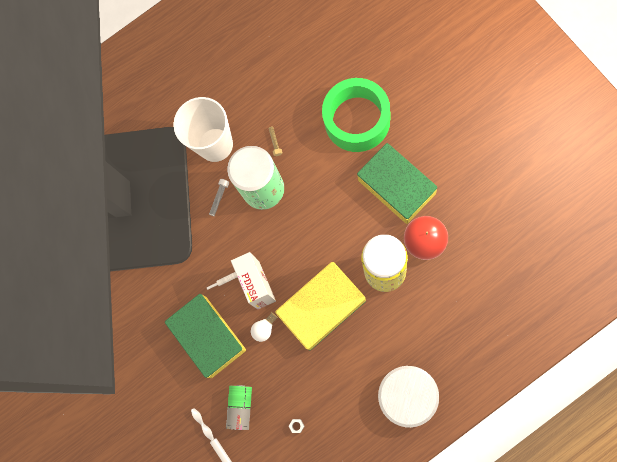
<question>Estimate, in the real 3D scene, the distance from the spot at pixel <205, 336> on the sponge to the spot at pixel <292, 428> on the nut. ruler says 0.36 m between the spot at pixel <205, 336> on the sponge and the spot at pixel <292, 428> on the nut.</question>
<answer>0.36 m.</answer>
